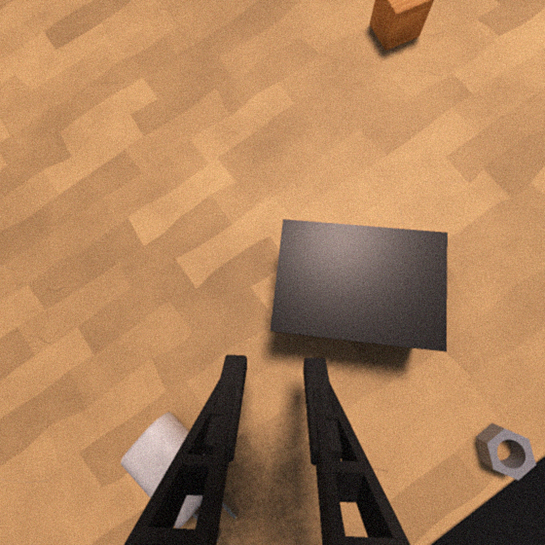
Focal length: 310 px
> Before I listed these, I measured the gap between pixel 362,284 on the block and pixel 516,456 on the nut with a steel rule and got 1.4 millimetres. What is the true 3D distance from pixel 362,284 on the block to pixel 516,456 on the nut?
About 115 millimetres, going by the photo. Is 1.4 millimetres a typo?
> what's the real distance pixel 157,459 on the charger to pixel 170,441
Just about 9 millimetres.
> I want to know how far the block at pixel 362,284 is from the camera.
It's about 137 millimetres away.
